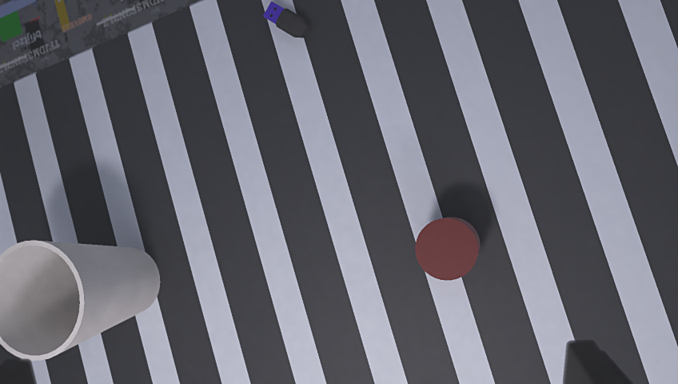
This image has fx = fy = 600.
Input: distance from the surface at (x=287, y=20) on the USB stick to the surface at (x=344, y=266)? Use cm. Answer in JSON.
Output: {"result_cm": 17.4}
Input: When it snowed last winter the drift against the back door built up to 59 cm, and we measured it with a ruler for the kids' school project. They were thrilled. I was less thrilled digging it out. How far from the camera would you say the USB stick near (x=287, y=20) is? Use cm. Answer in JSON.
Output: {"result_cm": 41.4}
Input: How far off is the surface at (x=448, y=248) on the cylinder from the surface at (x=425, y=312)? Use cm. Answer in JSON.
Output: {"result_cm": 6.6}
